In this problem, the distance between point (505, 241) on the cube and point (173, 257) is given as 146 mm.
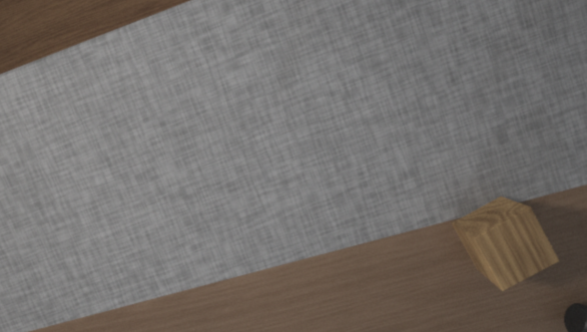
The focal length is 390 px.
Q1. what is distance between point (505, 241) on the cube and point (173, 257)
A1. 146 mm.

